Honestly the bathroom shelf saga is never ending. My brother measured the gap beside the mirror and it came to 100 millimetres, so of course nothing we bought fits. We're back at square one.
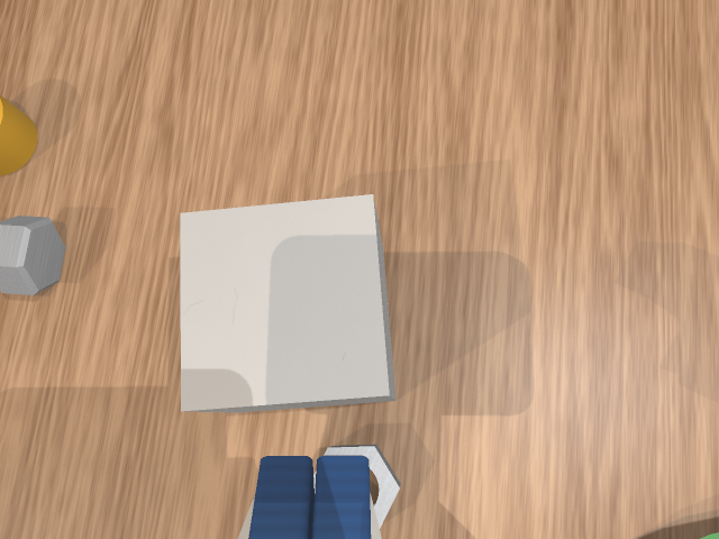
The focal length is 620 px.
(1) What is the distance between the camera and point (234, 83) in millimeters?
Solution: Approximately 245 millimetres.
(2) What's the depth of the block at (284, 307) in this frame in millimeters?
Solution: Approximately 167 millimetres.
